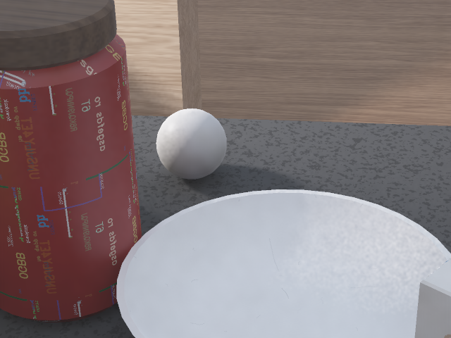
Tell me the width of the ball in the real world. approximately 3.7 centimetres
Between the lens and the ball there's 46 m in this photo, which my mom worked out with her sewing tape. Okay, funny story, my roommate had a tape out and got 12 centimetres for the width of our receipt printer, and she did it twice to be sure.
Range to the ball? It looks closer to 45.6 centimetres, so I'd double-check that 46 m.
